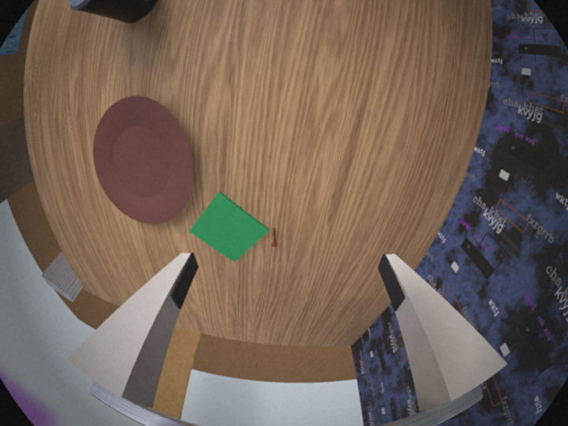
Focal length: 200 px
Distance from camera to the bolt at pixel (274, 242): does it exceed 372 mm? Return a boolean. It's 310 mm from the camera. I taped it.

false

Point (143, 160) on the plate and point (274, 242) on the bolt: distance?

235 mm

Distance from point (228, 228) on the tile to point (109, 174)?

228 mm

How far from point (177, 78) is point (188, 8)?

102 mm

